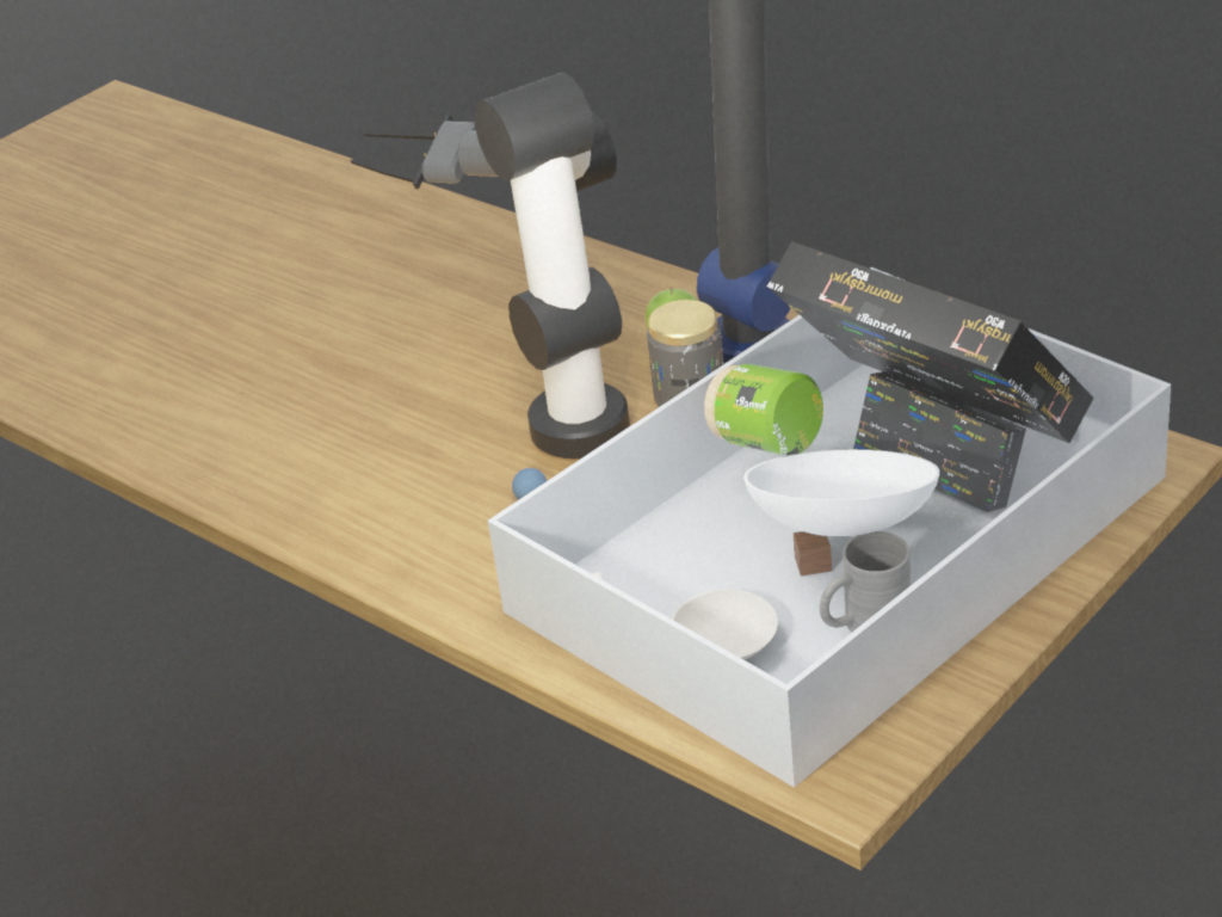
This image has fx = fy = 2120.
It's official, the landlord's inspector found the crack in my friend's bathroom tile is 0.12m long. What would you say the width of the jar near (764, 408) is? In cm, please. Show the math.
Depth: about 220.1 cm
Edge pixels: (755, 449), (772, 367)
Size in the image = sqrt((772 - 755)^2 + (449 - 367)^2) = 84 px
True size = depth * size in the image / focal length = 220.1 * 84 / 2120 = 8.7 cm
